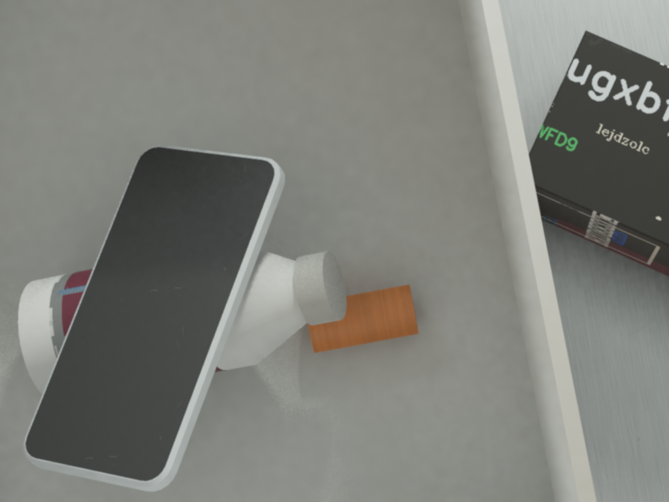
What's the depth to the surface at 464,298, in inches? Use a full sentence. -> In camera coordinates, the surface at 464,298 has a depth of 39.1 inches.
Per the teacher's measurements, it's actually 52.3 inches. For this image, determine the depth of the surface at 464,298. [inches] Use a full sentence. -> Seen from the camera, the surface at 464,298 lies at a depth of 52.3 inches.
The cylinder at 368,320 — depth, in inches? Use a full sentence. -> In camera coordinates, the cylinder at 368,320 has a depth of 51.2 inches.
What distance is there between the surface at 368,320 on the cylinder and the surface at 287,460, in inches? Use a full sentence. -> The Euclidean distance from the surface at 368,320 on the cylinder to the surface at 287,460 measures 3.9 inches.
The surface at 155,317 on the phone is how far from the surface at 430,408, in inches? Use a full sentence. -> The vector from the surface at 155,317 on the phone to the surface at 430,408 has a length of 7.6 inches.
